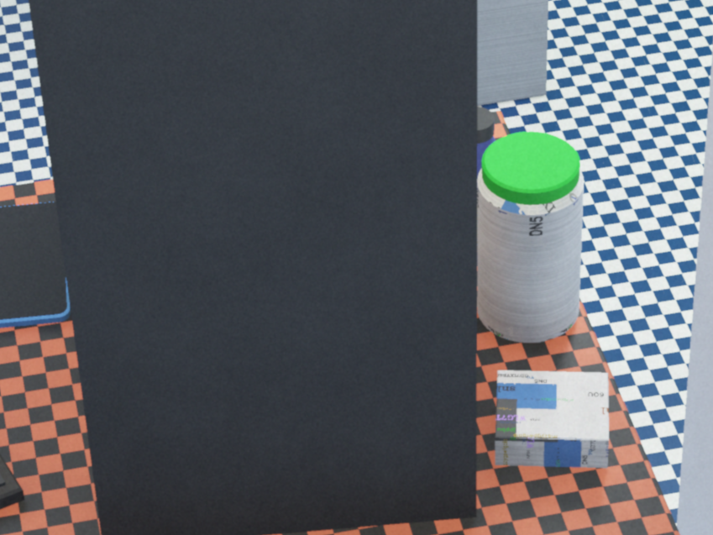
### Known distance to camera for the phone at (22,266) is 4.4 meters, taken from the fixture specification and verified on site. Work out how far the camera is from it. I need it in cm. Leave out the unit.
440

